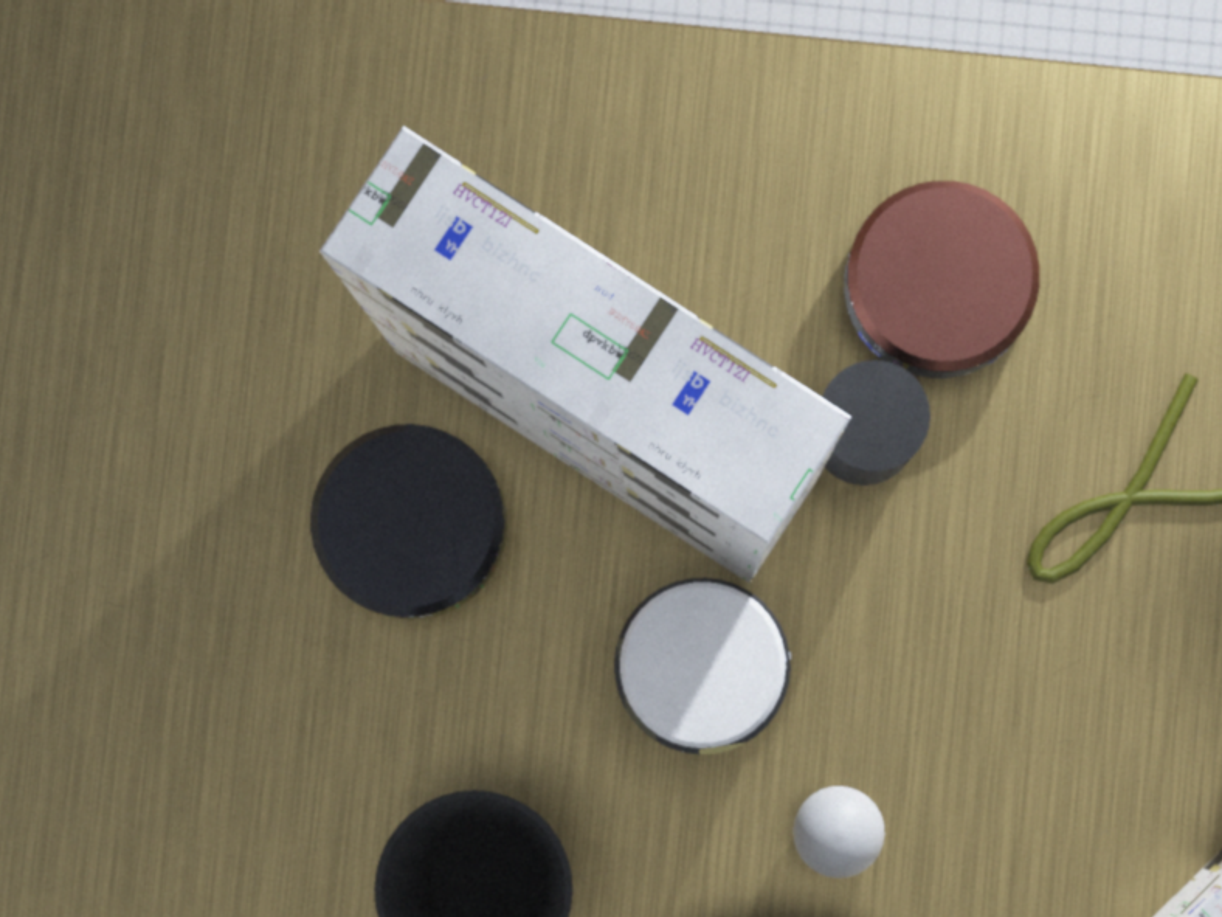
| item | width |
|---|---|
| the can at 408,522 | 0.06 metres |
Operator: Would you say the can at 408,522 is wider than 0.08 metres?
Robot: No.
